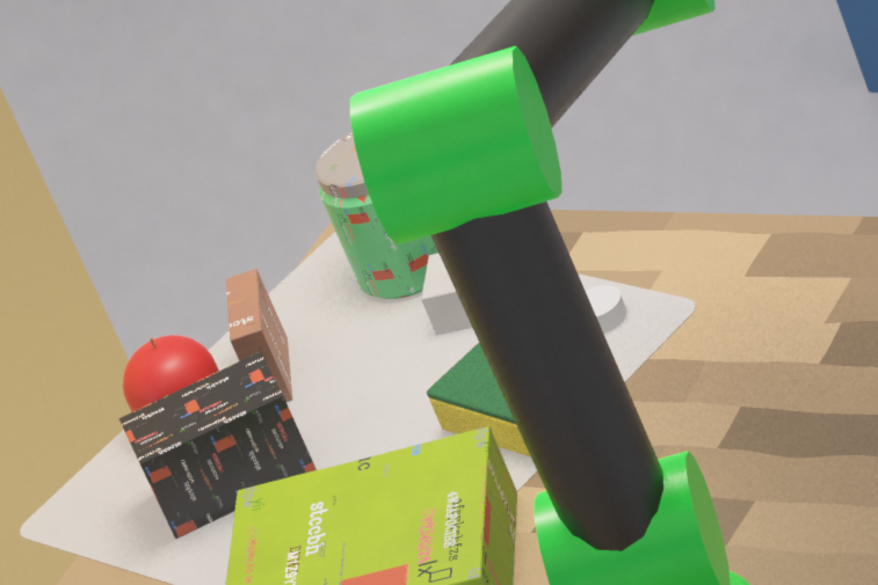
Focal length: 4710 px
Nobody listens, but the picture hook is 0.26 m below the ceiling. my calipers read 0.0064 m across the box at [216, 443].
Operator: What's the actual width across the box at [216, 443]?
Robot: Roughly 0.12 m. The 0.0064 m figure must have the wrong number or unit.
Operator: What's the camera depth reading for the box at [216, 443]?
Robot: 3.54 m
